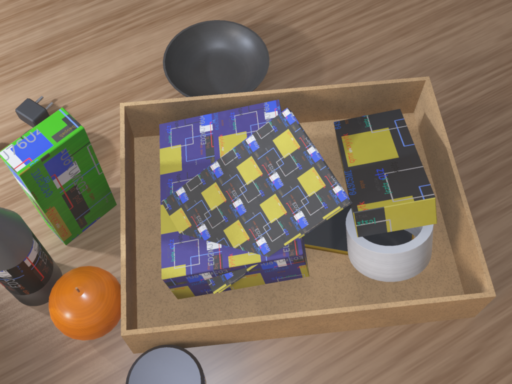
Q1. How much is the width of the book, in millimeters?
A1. 164 millimeters

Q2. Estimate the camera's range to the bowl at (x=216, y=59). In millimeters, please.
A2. 912 millimeters

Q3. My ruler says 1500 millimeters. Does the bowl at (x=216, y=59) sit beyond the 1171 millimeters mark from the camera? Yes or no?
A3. yes

